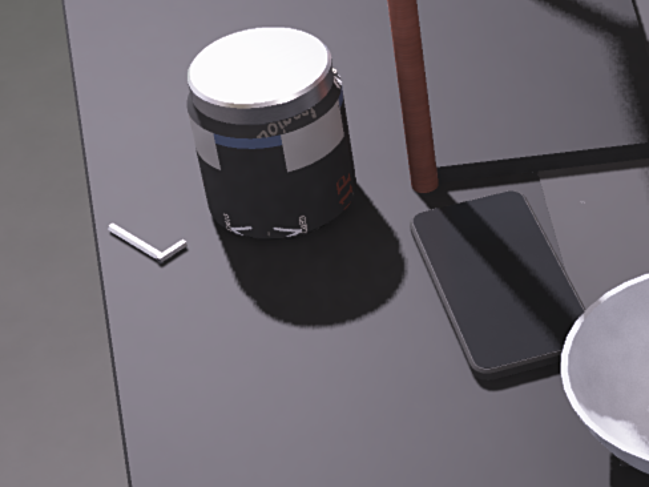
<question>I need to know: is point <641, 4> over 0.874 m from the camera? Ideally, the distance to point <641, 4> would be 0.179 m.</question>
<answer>Yep.</answer>
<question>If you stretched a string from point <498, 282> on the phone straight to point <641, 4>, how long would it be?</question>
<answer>Approx. 0.311 m.</answer>
